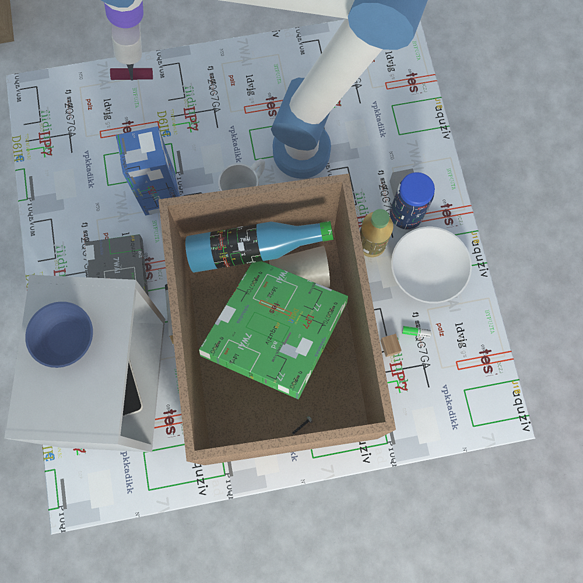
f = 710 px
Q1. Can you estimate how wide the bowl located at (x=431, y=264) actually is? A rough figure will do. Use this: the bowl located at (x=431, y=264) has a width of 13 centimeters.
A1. 13 centimeters.

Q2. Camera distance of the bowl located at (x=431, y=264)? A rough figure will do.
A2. 119 centimeters.

